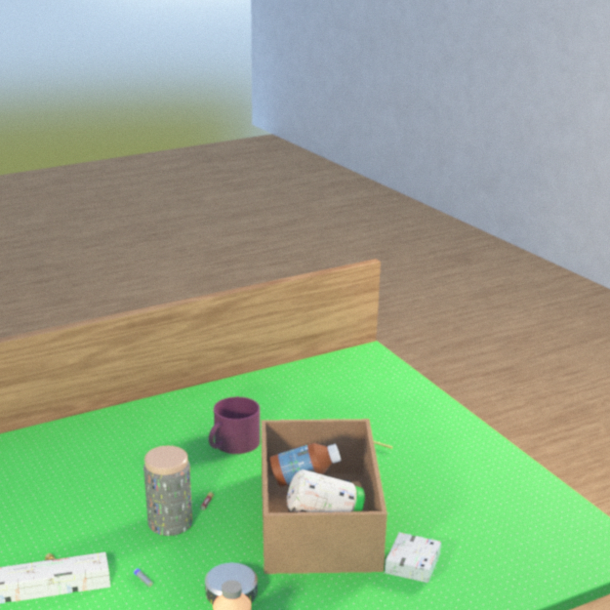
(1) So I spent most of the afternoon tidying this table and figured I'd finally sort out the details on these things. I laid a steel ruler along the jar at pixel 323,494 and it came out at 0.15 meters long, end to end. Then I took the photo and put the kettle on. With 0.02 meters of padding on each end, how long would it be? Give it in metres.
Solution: 0.19 meters
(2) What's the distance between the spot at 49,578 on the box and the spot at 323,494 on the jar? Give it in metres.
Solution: about 0.56 meters
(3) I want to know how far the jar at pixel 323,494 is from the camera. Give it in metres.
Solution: about 2.14 meters
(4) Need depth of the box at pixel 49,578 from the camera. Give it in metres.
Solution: about 2.07 meters
